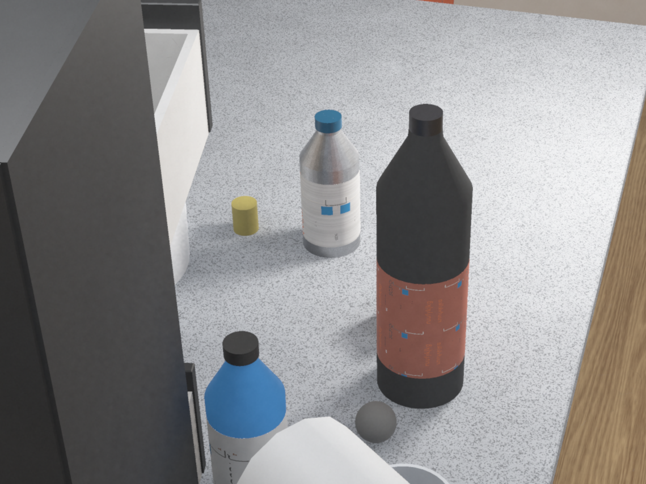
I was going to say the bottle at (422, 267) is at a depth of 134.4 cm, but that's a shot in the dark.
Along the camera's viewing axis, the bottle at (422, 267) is 115.3 cm out.
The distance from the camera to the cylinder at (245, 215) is 148.8 cm.
